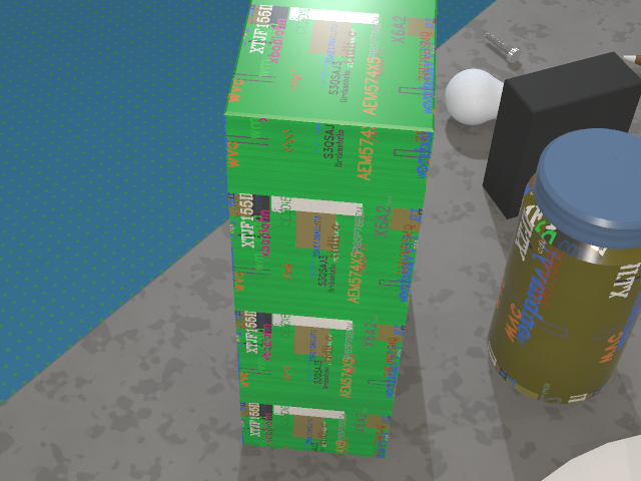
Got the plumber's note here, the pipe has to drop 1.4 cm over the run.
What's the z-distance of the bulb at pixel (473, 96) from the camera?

Around 57.1 cm.

